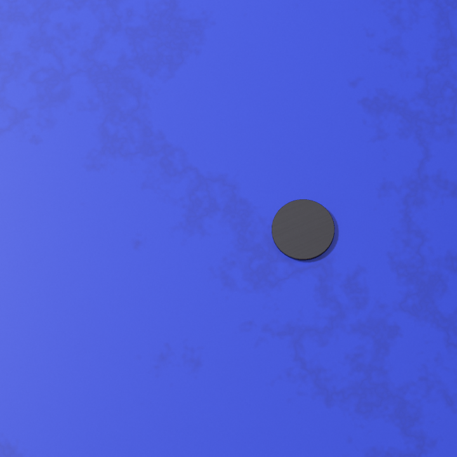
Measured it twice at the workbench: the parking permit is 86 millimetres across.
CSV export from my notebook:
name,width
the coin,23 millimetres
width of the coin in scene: 23 millimetres
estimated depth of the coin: 631 millimetres
